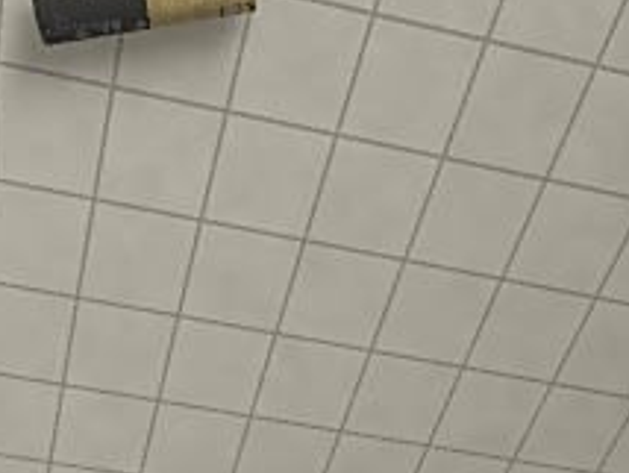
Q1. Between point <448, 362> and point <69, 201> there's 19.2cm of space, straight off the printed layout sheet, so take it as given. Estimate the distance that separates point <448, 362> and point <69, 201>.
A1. 19.2cm

